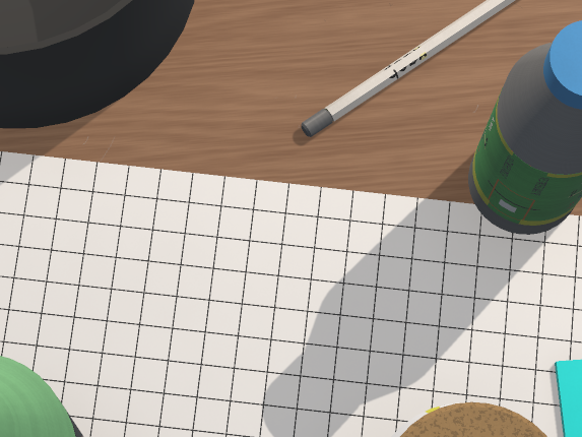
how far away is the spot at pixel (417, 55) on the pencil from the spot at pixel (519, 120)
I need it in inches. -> 5 in
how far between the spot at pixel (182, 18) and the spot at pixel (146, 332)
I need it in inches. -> 5.7 in
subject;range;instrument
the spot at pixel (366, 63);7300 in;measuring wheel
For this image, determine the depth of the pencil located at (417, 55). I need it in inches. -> 29 in
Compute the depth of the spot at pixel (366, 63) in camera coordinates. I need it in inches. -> That 7300 in doesn't fit this picture. I'd estimate 29.2 in.
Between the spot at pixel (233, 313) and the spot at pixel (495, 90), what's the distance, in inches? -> 6.3 in
